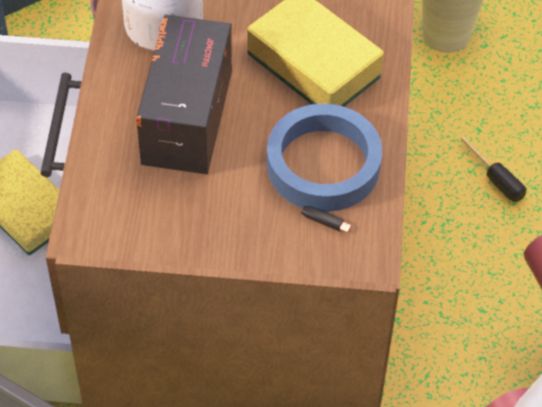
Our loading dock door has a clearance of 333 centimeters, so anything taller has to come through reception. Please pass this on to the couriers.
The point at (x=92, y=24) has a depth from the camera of 183 centimeters.
